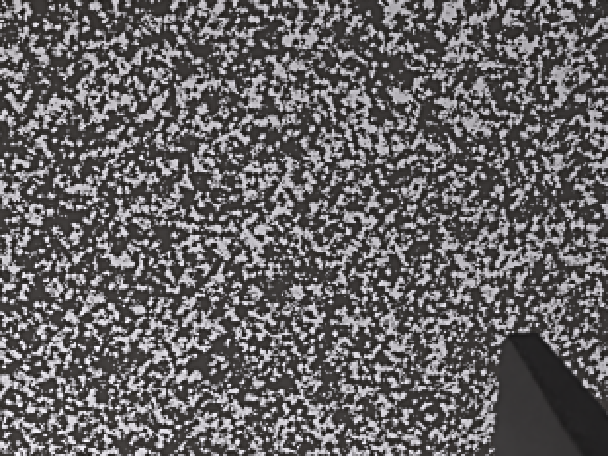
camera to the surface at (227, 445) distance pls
about 345 mm
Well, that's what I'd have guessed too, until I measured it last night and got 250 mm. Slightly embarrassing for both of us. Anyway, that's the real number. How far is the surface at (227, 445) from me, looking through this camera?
250 mm
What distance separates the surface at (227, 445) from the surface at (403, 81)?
about 88 mm
